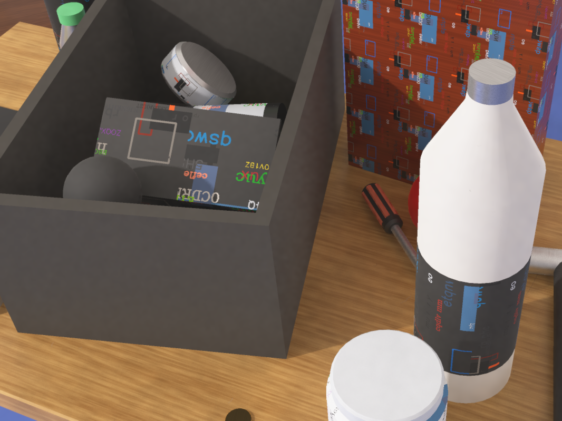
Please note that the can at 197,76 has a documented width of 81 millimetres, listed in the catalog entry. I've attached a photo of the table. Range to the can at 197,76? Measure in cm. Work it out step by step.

Physical size ≈ 8.1 cm, as given
Opposite edges: (171, 51), (224, 104)
Size in the image = √((224 - 171)² + (104 - 51)²) = 75 px
Focal length ≈ 850 px
Distance = focal length · physical size / size in the image = 850 · 8.1 / 75 = 91.8 cm
